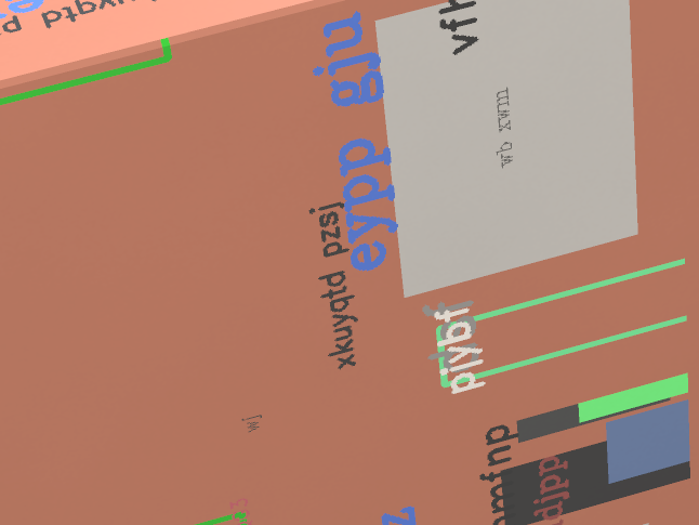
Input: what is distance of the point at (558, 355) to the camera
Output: 46.6 centimeters
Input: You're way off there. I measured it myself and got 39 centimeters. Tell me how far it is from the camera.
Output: 39 centimeters
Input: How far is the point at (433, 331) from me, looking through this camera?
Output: 38.1 centimeters
